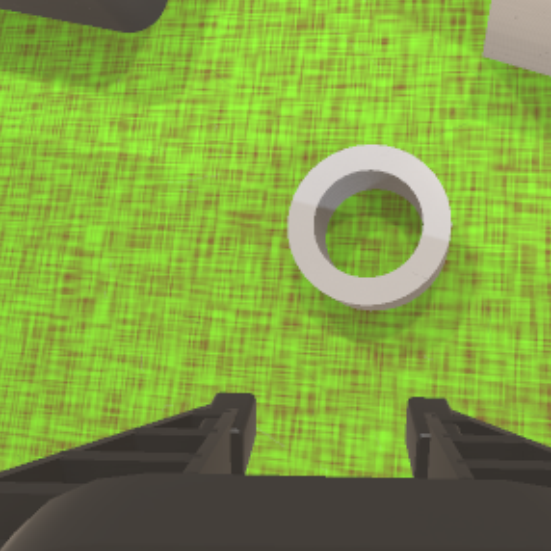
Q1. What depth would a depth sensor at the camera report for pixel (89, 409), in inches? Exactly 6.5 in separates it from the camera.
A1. 6.5 in.

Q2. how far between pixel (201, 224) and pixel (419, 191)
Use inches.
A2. 2.5 in.

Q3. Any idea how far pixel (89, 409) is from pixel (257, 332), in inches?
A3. 2.1 in.

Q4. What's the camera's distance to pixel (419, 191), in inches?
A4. 5.2 in.

